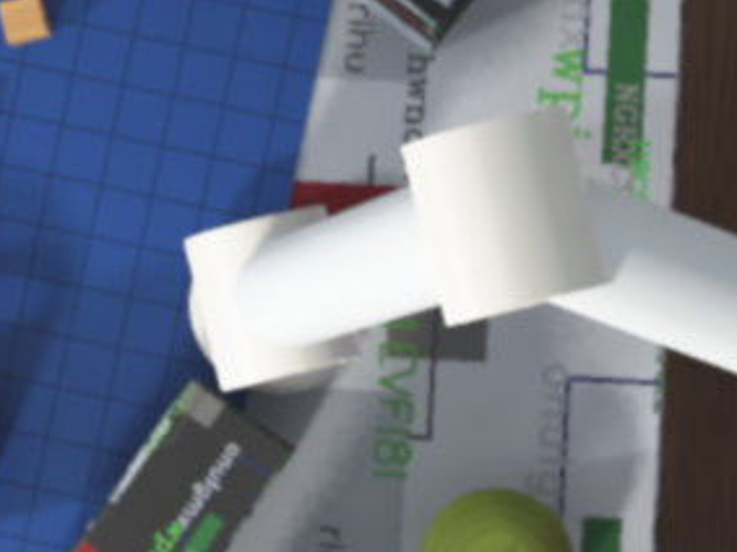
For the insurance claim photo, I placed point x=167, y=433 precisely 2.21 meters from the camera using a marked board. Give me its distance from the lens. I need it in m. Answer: 2.21 meters.
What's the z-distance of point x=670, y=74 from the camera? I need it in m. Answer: 2.32 meters.
